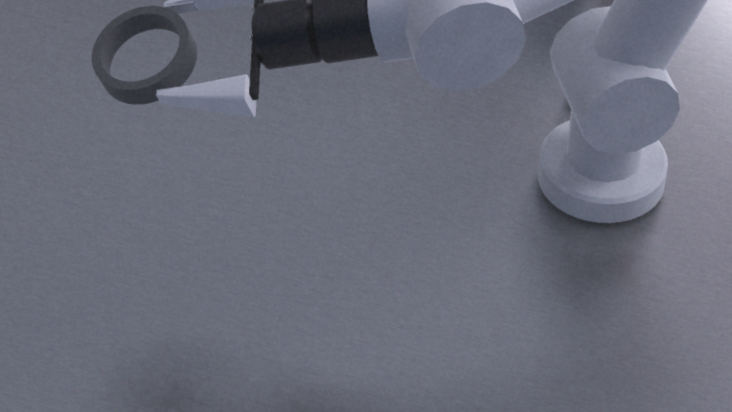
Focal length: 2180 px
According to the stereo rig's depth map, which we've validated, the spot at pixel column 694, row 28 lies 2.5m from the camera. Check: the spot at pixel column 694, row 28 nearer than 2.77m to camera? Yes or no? Yes
